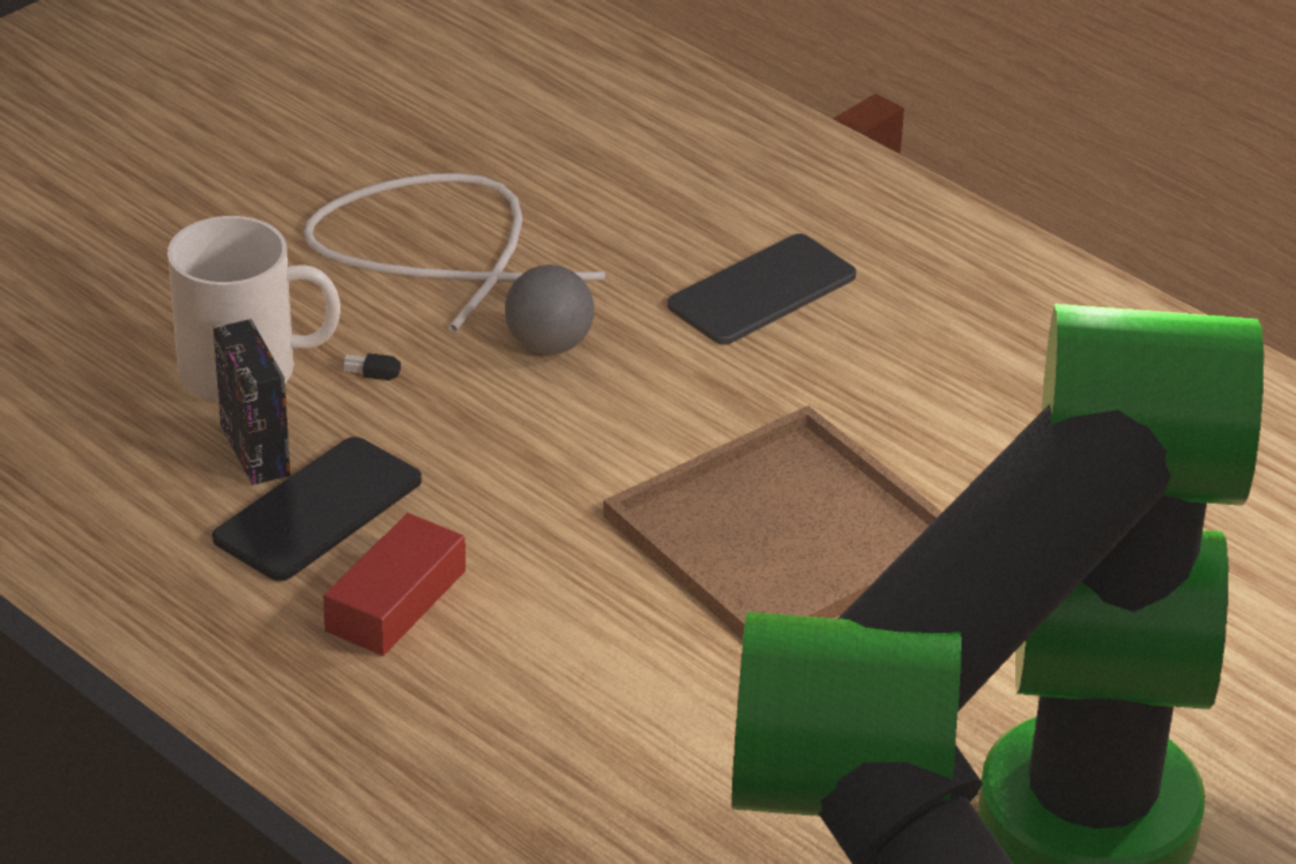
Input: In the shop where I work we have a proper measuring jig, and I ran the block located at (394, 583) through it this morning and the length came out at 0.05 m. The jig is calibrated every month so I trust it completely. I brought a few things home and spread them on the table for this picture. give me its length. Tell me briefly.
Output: The span of the block located at (394, 583) along its longest direction is 0.05 m.
